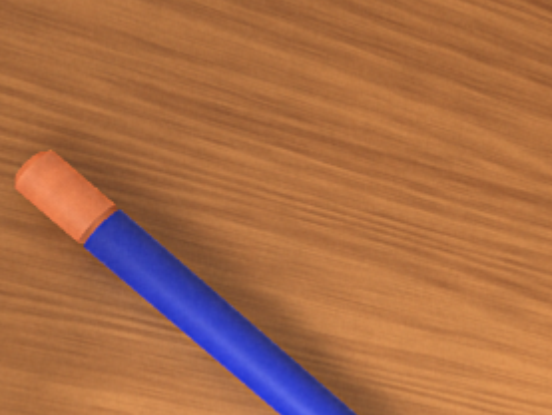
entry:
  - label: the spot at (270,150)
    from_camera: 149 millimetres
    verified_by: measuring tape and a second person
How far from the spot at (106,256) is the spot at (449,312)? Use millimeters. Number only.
49
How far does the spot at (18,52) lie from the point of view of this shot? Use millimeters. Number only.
146
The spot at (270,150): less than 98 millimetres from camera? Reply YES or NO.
NO.
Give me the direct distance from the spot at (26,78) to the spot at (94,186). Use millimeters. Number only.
17
